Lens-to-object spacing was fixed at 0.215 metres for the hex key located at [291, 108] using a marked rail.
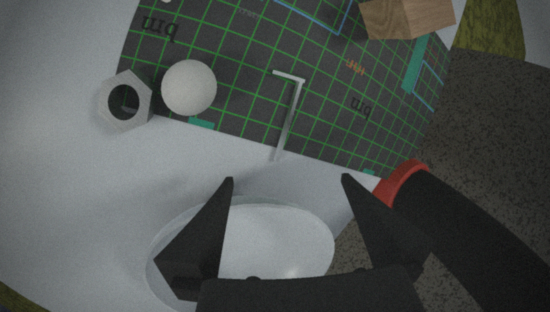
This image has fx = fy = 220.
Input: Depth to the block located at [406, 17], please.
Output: The depth is 0.146 metres.
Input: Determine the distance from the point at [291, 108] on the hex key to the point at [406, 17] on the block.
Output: Straight line: 0.15 metres.
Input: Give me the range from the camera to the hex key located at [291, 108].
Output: It's 0.215 metres.
